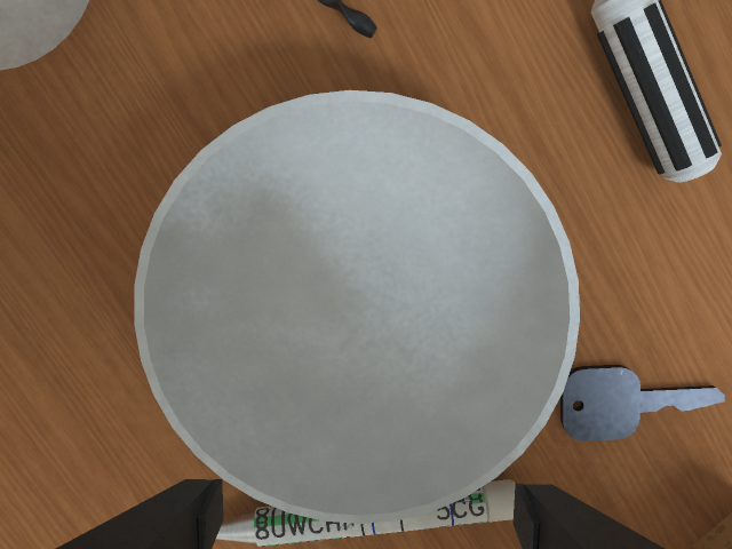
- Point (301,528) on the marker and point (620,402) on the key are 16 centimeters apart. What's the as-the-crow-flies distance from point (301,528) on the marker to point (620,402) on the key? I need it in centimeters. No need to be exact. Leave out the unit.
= 16
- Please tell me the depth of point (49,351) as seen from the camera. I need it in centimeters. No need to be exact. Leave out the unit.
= 29
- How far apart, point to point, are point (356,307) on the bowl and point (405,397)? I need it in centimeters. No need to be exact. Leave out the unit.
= 5
